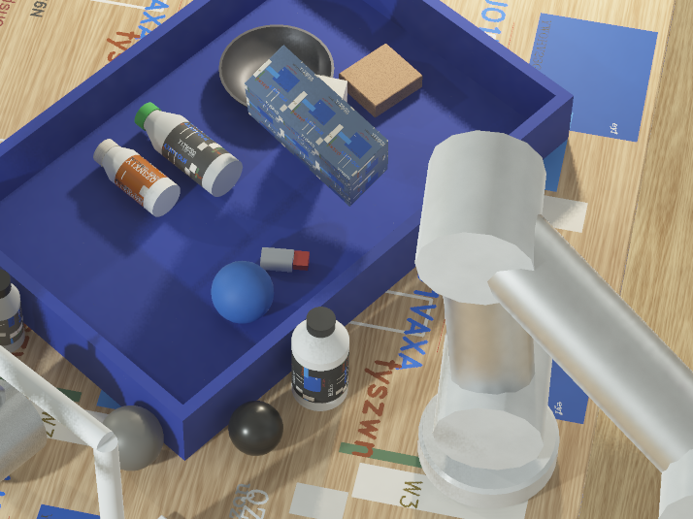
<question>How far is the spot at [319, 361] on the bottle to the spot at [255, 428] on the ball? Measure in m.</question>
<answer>It comes to 0.09 meters.</answer>
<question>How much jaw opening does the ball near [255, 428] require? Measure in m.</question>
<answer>Somewhere near 0.06 meters.</answer>
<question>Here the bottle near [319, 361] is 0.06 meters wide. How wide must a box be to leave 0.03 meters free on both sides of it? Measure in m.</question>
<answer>That would be 0.12 meters.</answer>
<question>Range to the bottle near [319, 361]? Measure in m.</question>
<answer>The depth is 2.9 meters.</answer>
